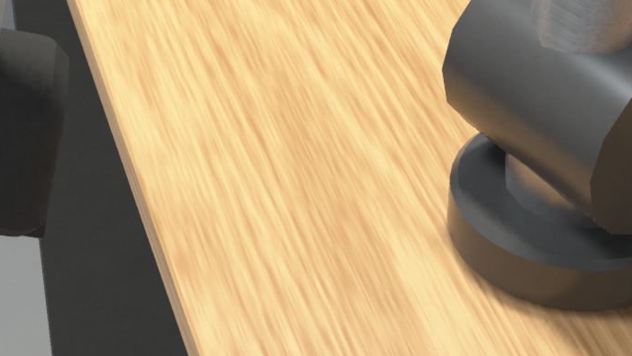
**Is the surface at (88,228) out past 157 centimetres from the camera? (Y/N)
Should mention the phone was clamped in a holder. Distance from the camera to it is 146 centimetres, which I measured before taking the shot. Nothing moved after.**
N

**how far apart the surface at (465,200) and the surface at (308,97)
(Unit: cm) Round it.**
15 centimetres

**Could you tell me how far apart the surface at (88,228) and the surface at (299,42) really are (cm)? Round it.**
53 centimetres

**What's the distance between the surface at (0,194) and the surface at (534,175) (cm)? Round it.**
44 centimetres

